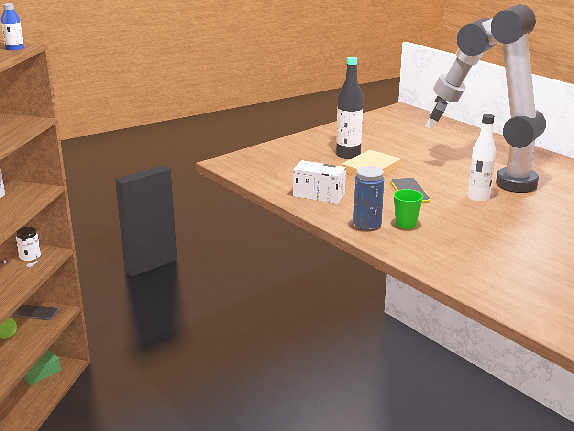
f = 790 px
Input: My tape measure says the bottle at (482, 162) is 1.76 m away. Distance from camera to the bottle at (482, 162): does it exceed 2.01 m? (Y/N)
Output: N
